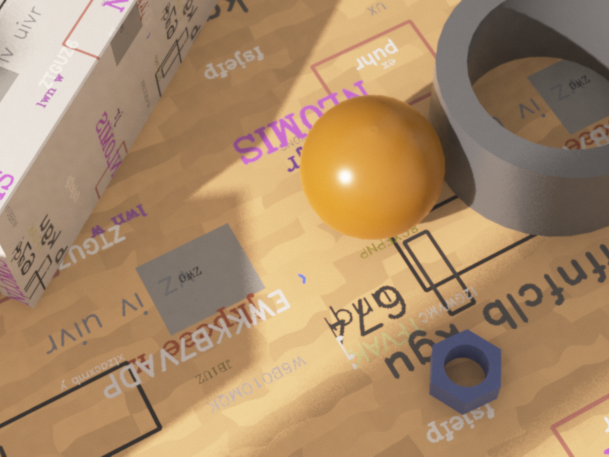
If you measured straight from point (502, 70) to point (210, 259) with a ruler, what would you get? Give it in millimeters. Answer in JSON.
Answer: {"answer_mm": 153}
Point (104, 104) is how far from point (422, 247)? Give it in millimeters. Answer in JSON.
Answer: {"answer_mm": 139}
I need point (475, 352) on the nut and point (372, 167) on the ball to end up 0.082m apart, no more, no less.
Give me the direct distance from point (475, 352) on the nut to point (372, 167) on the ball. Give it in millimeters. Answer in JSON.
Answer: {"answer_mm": 81}
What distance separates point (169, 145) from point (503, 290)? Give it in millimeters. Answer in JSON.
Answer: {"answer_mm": 153}
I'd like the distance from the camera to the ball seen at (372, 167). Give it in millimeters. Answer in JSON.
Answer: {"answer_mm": 457}
